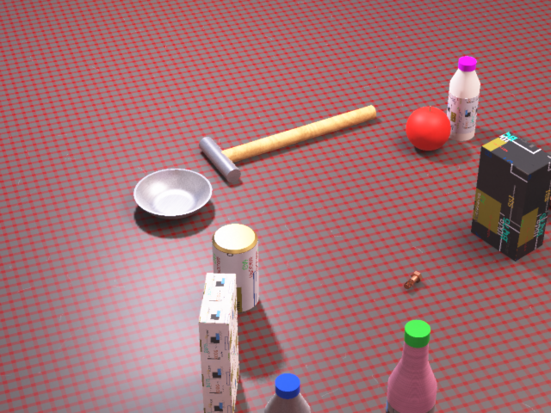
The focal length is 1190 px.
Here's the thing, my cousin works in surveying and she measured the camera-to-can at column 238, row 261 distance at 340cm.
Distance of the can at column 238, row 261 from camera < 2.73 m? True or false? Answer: false
